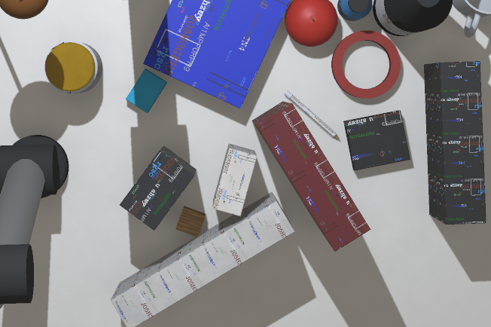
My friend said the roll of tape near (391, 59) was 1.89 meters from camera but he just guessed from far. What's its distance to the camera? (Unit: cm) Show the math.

Physical size ≈ 10.6 cm
Edge pixels: (331, 64), (400, 64)
Apparent size = 400 - 331 = 69 px
Focal length ≈ 1440 px
Depth = focal length · physical size / apparent size = 1440 · 10.6 / 69 = 221.2 cm
